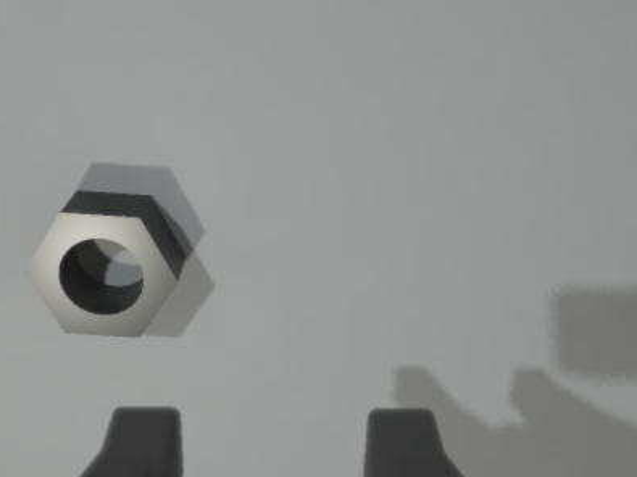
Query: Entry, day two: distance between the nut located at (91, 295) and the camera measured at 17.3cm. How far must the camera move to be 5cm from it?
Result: 12.3cm
